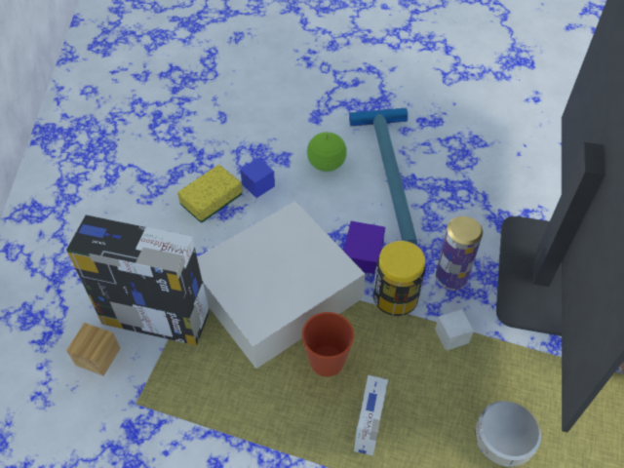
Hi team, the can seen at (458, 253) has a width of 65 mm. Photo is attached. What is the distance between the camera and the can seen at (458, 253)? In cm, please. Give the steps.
Real size ≈ 6.5 cm (from the question)
Endpoints: (441, 248), (474, 258)
Size in the image = √((474 - 441)² + (258 - 248)²) = 34 px
Focal length ≈ 710 px
Distance from the camera = focal length × real size / size in the image = 710 × 6.5 / 34 = 135.7 cm
